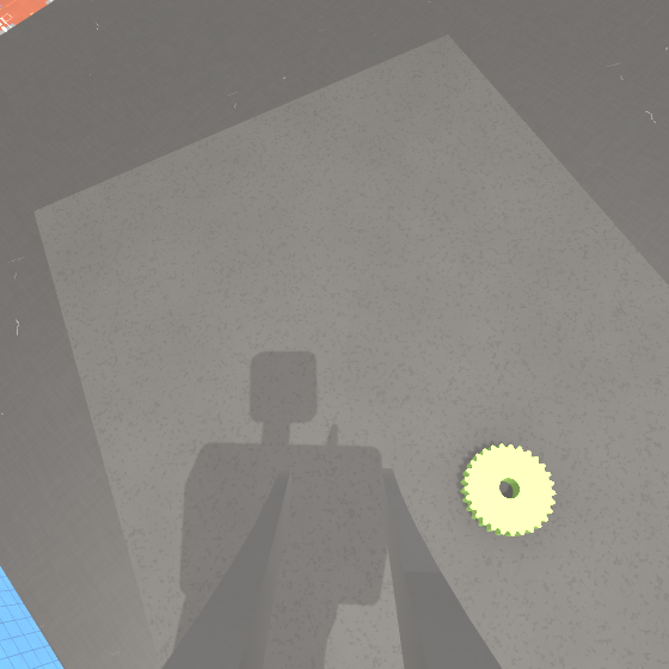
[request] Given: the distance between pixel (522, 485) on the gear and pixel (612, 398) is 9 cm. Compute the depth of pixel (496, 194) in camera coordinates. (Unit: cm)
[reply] 39.8
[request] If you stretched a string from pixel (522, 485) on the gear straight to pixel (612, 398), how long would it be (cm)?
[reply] 9
